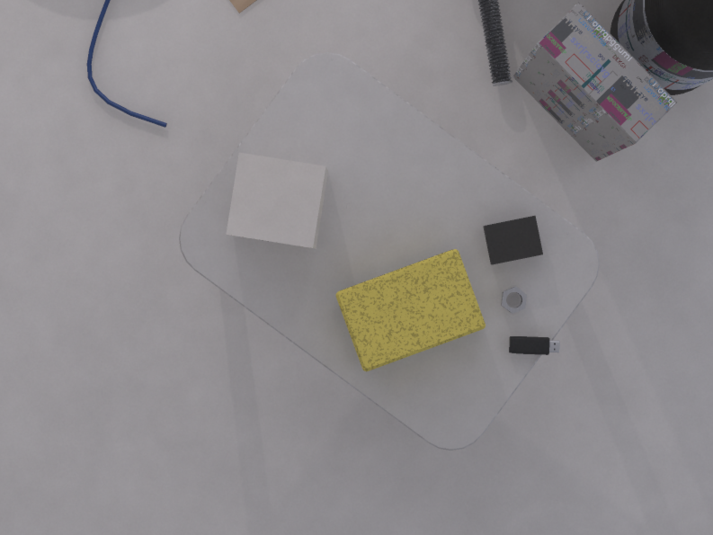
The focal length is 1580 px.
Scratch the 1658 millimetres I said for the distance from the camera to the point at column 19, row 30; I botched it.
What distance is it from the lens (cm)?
119.7 centimeters
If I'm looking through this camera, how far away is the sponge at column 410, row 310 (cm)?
103.6 centimeters
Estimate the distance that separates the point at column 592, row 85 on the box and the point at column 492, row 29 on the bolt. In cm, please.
18.1 centimeters
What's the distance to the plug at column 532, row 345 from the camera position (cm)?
106.3 centimeters
